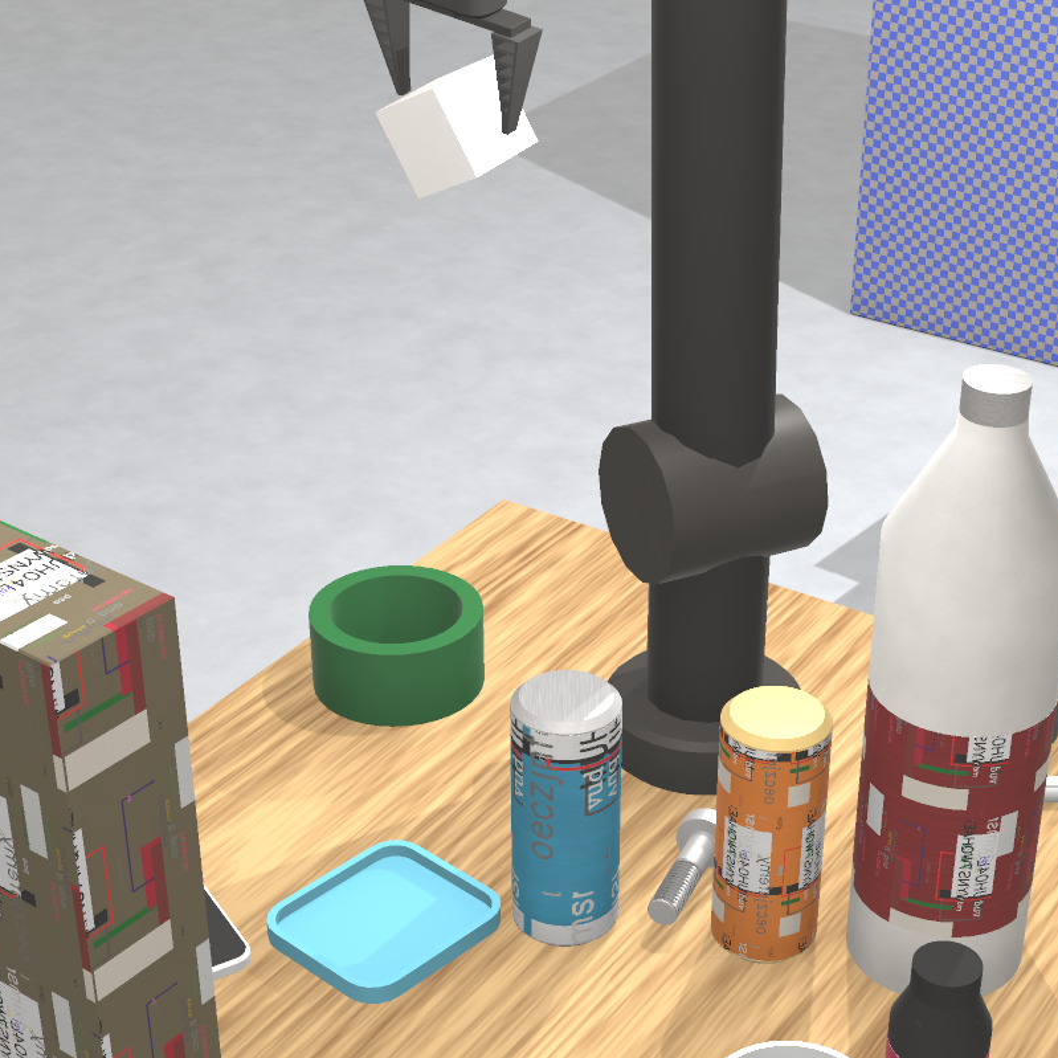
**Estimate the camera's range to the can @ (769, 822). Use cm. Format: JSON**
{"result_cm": 105}

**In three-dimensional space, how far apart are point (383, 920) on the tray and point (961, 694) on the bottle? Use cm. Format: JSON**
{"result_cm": 32}

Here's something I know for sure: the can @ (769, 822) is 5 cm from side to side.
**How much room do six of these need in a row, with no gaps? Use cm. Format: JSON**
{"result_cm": 30}

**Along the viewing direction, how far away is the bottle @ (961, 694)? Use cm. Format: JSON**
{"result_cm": 95}

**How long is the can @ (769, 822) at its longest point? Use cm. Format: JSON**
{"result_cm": 13}

